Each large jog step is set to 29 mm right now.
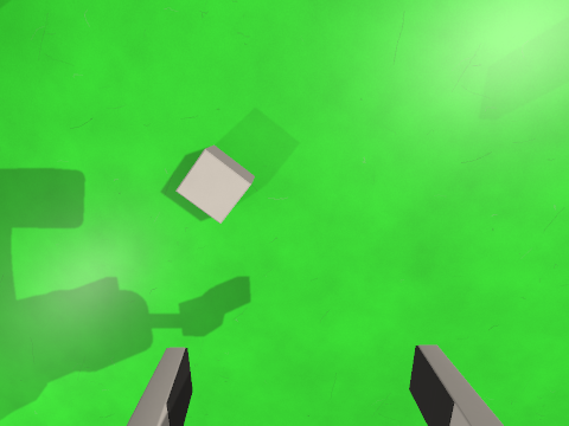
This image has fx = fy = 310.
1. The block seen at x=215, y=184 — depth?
175 mm
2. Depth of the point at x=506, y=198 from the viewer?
206 mm
